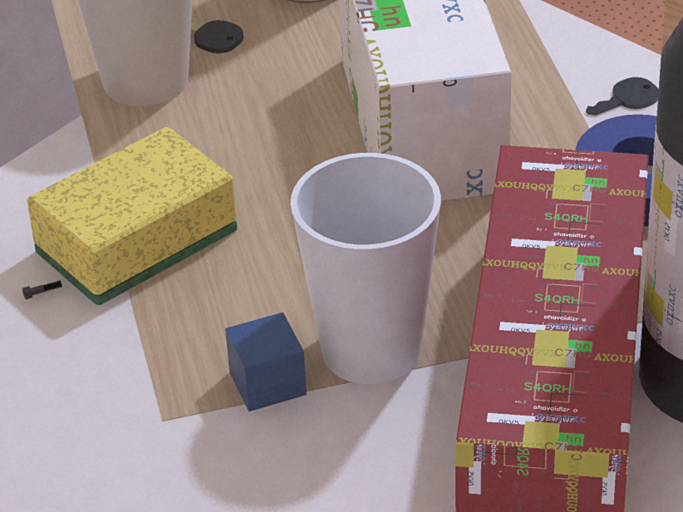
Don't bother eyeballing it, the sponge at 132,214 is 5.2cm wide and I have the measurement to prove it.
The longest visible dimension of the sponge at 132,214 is 8cm.
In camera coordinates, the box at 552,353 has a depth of 78cm.
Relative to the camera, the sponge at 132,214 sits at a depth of 86.9cm.
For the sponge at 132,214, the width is 5.2cm.
